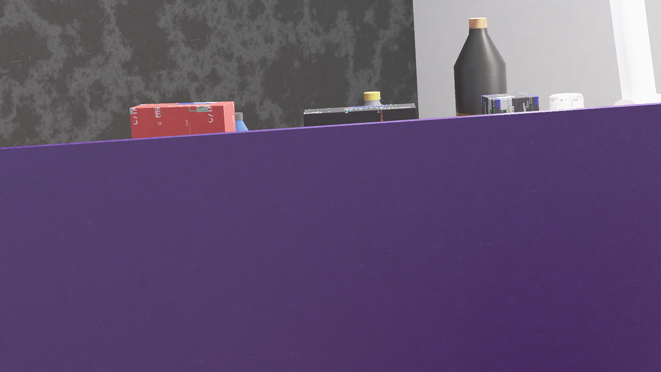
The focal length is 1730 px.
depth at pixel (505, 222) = 2.52 meters
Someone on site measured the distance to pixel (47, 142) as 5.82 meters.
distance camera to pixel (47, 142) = 5.82 meters
